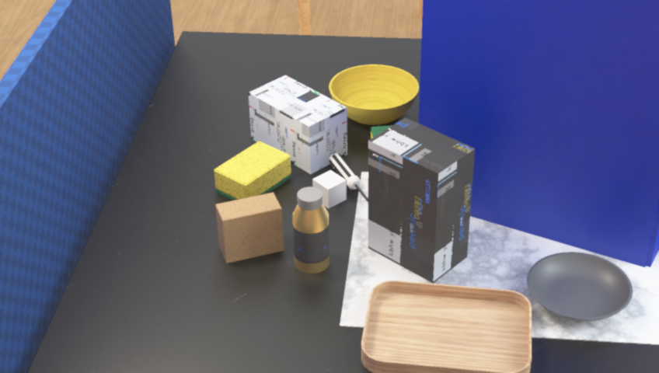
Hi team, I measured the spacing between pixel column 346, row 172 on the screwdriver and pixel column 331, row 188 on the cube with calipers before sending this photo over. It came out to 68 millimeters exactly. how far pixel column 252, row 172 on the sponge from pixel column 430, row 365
roughly 502 millimeters
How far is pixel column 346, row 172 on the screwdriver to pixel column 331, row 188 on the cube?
68 millimeters
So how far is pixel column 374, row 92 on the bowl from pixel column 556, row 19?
roughly 605 millimeters
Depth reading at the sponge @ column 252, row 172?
roughly 1794 millimeters
